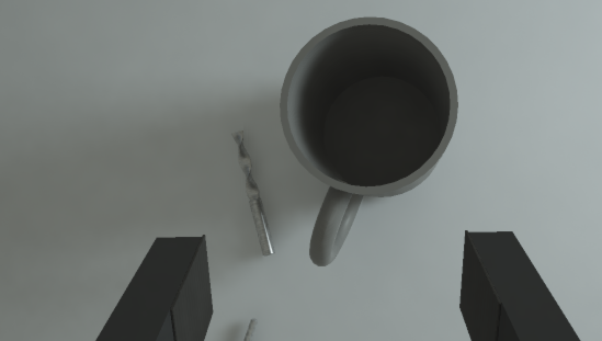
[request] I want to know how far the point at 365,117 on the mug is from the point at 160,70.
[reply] It's about 123 millimetres.
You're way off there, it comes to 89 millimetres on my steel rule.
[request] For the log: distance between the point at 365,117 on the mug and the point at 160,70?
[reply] 89 millimetres
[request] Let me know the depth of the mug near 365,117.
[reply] The depth is 236 millimetres.
